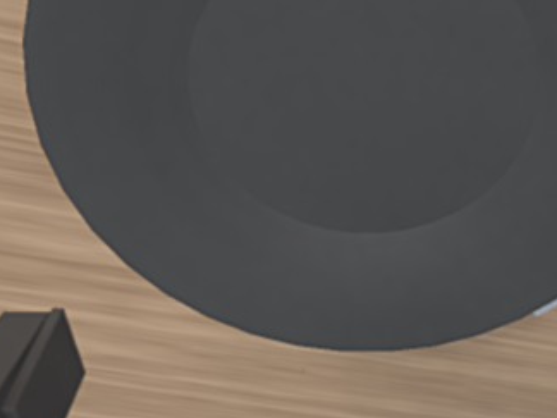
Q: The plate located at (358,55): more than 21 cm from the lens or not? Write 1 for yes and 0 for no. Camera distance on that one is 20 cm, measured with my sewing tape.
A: 0
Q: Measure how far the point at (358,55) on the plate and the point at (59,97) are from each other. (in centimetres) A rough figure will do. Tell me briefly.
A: 7 cm
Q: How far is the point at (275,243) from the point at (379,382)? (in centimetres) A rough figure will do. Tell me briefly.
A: It comes to 7 cm.
